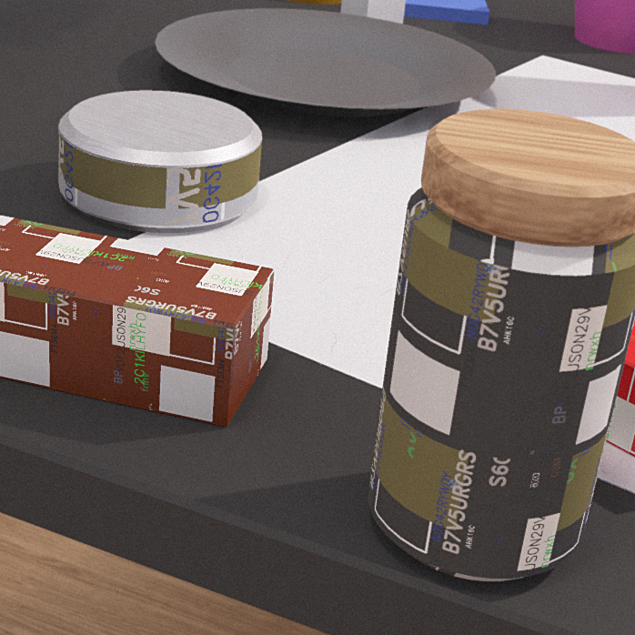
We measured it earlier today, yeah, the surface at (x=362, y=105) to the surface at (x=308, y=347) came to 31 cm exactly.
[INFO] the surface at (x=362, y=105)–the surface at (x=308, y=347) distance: 31 cm.
